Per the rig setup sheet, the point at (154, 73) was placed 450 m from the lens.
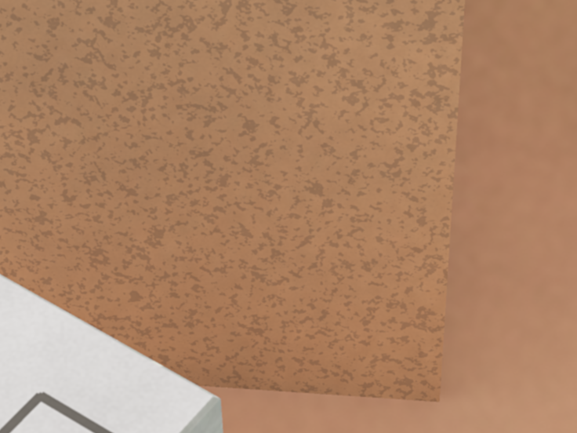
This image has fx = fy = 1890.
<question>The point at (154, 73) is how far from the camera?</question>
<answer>It looks closer to 450mm, so I'd double-check that 450 m.</answer>
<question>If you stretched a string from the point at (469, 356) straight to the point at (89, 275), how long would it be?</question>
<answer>113mm</answer>
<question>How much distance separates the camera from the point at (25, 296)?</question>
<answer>290mm</answer>
